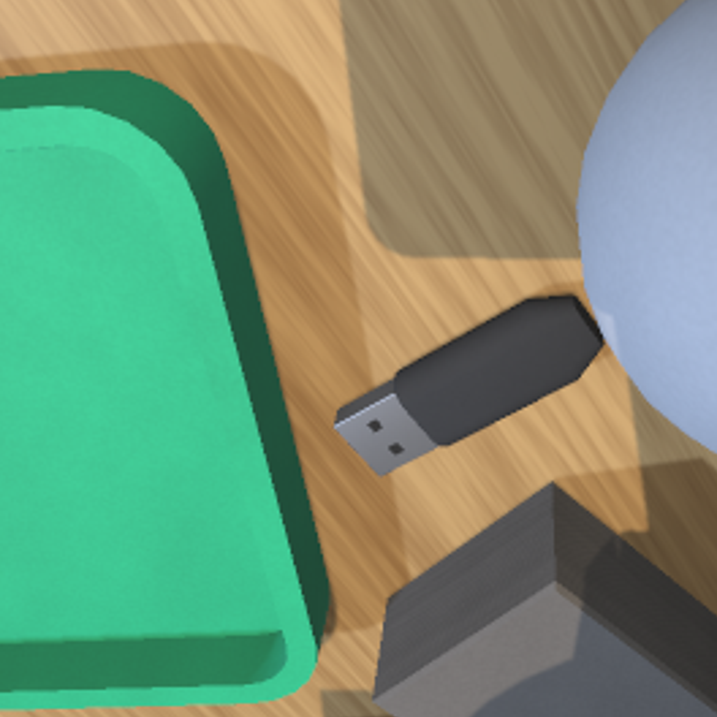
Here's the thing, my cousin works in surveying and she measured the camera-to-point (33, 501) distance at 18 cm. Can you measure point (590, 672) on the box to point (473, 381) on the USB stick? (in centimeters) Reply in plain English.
5.1 cm
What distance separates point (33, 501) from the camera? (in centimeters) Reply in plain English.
18 cm, as you mentioned.
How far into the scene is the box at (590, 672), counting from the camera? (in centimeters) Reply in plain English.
The depth is 15.6 cm.
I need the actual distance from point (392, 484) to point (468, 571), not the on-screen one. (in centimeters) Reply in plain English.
1.9 cm
